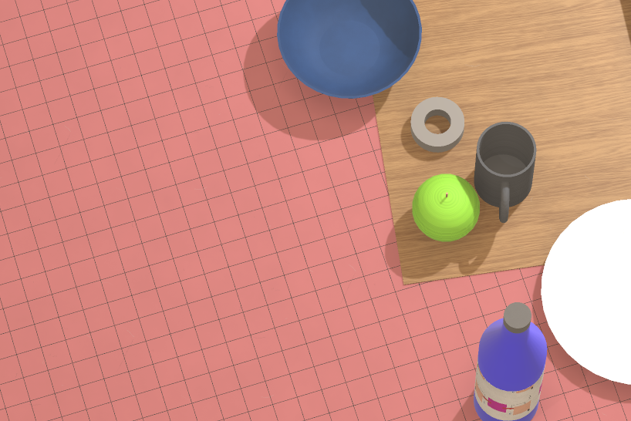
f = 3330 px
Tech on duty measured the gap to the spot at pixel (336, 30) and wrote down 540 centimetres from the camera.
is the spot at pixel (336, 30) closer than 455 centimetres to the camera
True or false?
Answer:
False.
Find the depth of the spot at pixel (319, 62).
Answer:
Approximately 538 centimetres.
